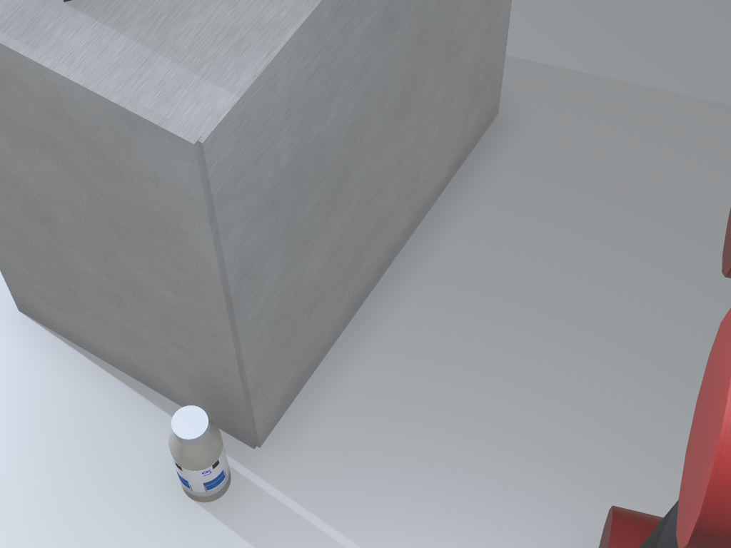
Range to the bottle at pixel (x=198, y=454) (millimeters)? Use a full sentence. The bottle at pixel (x=198, y=454) has a depth from the camera of 1137 mm.
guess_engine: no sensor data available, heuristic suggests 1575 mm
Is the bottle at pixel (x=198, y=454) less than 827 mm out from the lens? no
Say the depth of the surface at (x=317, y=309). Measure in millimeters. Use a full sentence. In camera coordinates, the surface at (x=317, y=309) has a depth of 1199 mm.
